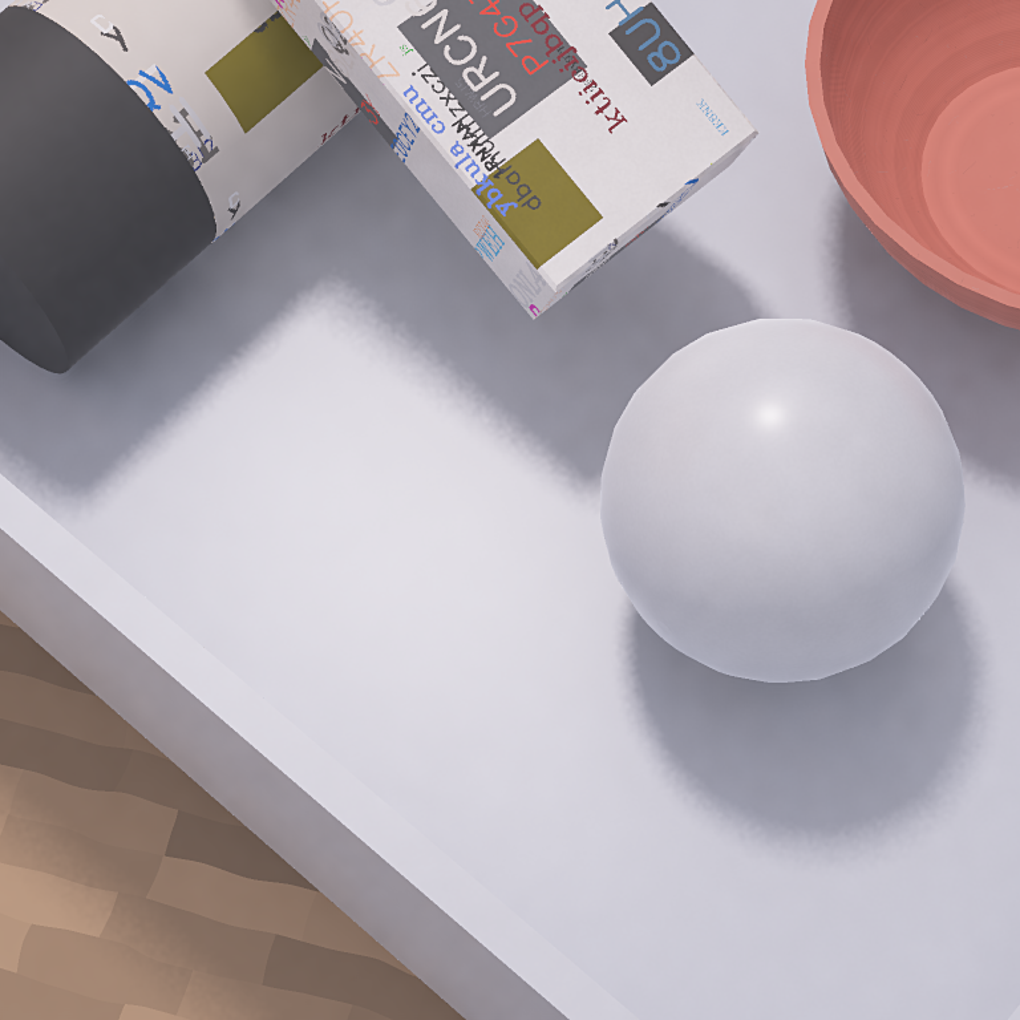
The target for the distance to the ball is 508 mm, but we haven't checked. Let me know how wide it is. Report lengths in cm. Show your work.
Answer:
Distance from the camera: about 39.5 cm
Endpoints: (600, 500), (964, 500)
Apparent span = 964 - 600 = 364 px
Focal length: about 2220 px
Actual span = distance from the camera * apparent span / focal length = 39.5 * 364 / 2220 = 6.5 cm
